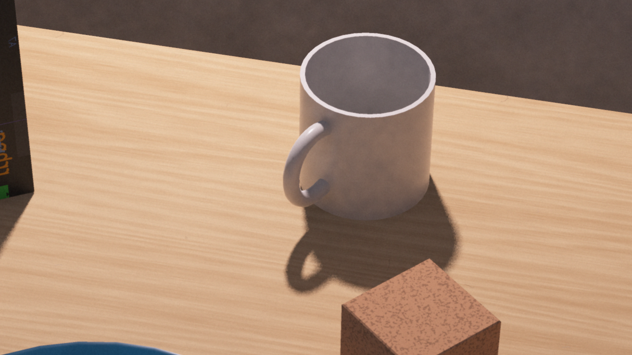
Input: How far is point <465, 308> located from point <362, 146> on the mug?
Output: approx. 161 millimeters
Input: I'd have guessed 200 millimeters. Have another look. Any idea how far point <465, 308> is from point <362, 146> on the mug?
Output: approx. 161 millimeters
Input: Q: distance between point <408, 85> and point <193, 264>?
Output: approx. 178 millimeters
